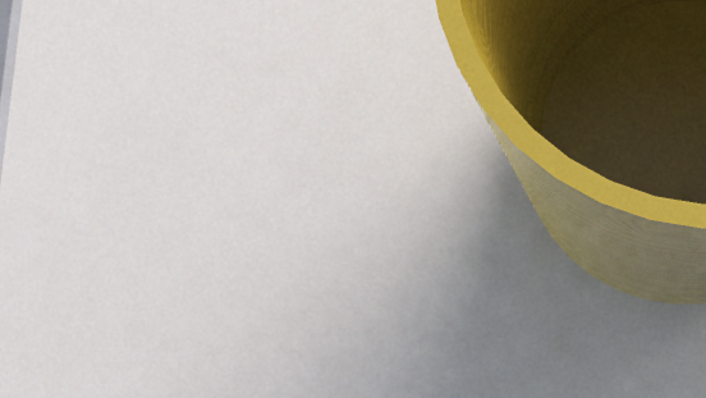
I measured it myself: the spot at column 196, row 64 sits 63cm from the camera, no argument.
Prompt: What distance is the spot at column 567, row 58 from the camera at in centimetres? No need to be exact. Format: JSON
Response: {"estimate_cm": 62}

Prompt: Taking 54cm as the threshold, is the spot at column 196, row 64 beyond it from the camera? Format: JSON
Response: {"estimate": true}

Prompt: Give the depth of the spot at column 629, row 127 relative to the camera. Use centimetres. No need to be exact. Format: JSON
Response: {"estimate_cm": 62}

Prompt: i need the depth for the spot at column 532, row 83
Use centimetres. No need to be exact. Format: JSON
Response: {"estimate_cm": 60}

